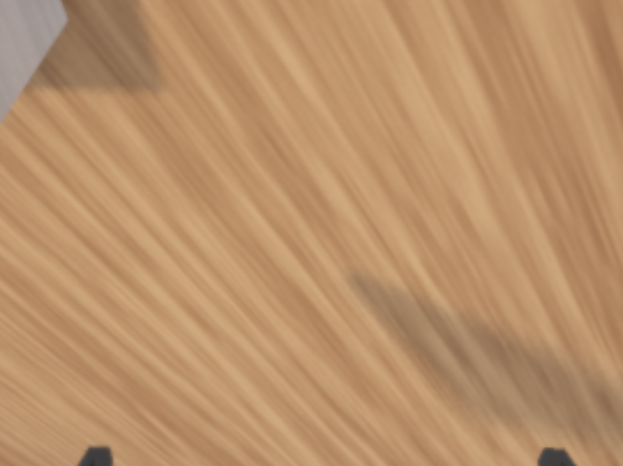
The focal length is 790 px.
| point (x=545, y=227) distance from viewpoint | 16.1 cm. |
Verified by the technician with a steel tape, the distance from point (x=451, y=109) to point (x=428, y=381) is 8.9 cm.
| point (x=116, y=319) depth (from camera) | 21.7 cm. |
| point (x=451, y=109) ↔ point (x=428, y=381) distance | 8.9 cm. |
